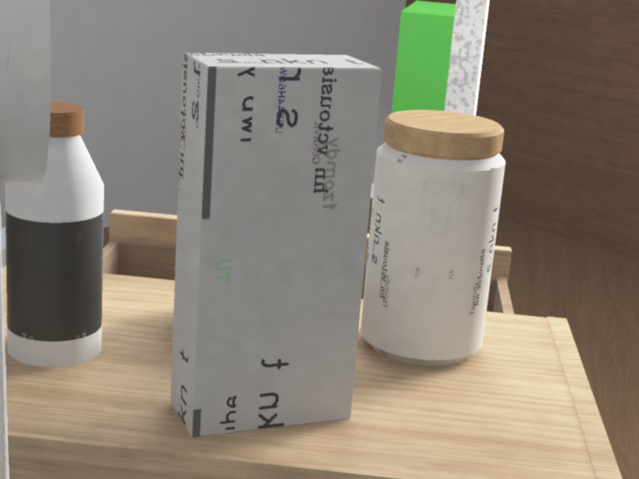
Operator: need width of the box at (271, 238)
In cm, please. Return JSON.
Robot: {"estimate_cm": 9.2}
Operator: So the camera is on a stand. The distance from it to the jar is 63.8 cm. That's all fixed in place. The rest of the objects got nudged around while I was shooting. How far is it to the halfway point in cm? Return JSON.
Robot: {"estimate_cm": 31.9}
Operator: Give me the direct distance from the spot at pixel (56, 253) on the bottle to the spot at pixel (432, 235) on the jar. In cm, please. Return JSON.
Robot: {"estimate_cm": 21.1}
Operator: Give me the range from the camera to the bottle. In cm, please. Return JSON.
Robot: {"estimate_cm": 60.9}
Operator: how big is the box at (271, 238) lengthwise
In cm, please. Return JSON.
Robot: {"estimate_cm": 19}
